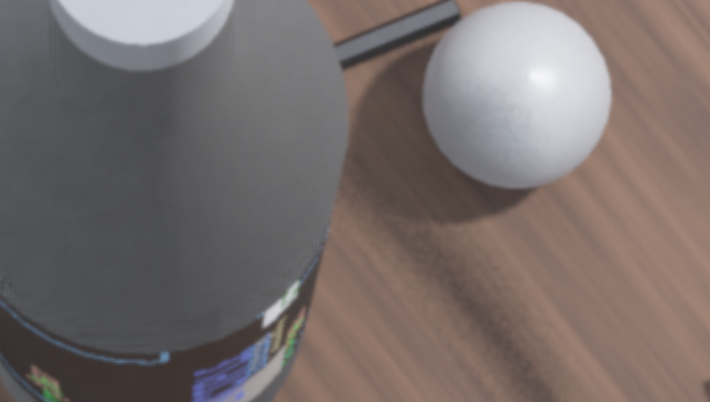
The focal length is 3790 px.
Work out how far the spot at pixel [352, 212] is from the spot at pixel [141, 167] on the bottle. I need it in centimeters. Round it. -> 24cm.
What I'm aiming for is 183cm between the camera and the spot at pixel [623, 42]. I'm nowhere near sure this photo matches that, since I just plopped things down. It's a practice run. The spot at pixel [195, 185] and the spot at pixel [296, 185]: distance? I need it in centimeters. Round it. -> 3cm.
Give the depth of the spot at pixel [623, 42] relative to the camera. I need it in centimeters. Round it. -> 90cm.
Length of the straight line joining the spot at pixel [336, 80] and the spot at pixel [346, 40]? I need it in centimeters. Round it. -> 19cm.
